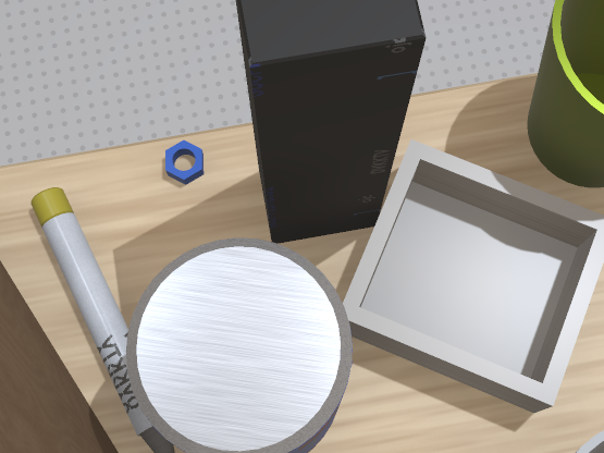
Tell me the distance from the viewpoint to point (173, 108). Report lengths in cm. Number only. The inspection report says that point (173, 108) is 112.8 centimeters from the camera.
112.8
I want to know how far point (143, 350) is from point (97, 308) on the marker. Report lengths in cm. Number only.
10.5
